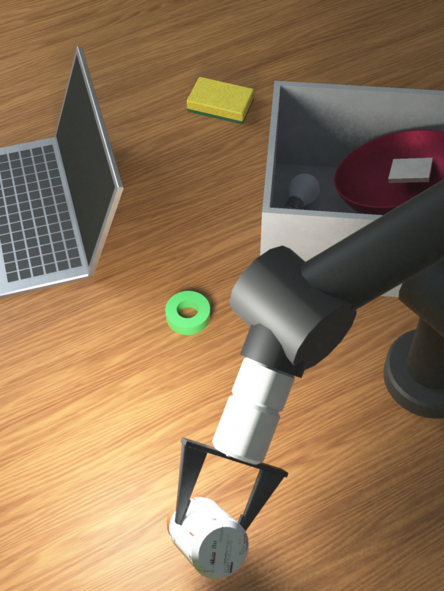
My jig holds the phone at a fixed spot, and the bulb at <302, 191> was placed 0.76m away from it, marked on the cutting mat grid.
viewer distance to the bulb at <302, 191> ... 0.76m
